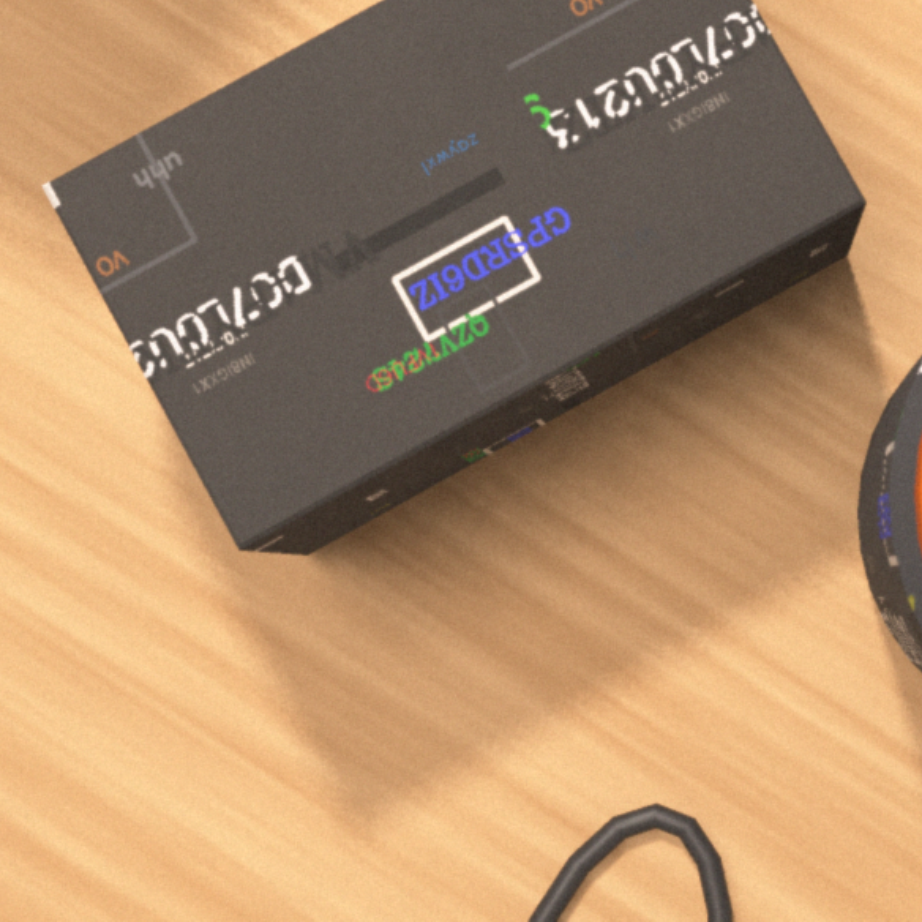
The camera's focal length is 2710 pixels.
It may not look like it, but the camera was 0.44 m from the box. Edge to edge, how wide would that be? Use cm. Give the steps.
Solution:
Depth ≈ 44.0 cm (as stated)
Edge pixels: (148, 385), (774, 42)
Size in the image = sqrt((774 - 148)^2 + (385 - 42)^2) = 714 px
Physical size = depth * size in the image / focal length = 44.0 * 714 / 2710 = 11.6 cm
